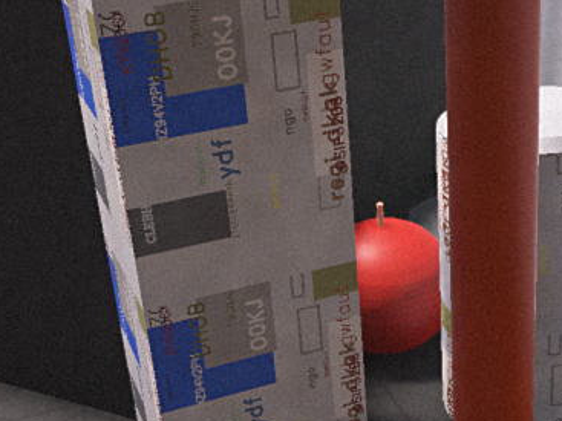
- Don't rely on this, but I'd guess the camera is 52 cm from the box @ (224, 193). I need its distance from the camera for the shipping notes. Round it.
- Approximately 30 cm.
